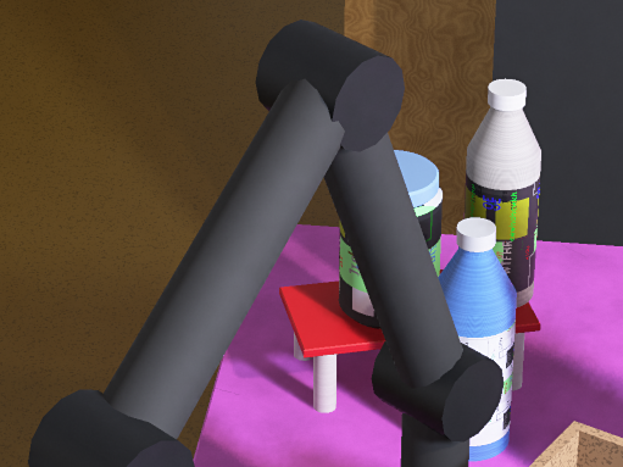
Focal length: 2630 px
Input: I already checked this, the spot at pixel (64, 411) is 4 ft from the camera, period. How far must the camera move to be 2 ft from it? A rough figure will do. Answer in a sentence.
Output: Going by the figure you gave, it's 2 ft.
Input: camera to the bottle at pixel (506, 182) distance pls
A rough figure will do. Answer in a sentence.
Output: The depth of the bottle at pixel (506, 182) is 6 ft.
